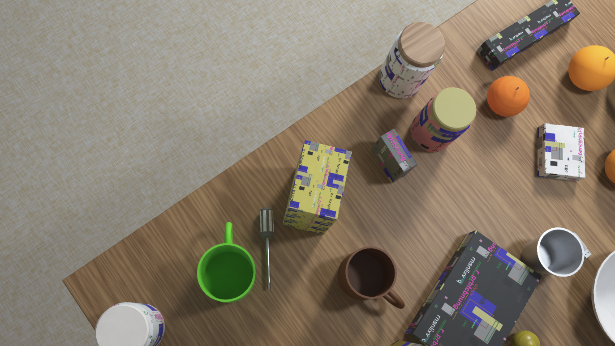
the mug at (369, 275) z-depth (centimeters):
92.6
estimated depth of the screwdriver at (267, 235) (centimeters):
91
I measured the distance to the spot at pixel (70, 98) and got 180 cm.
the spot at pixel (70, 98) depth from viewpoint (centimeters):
180
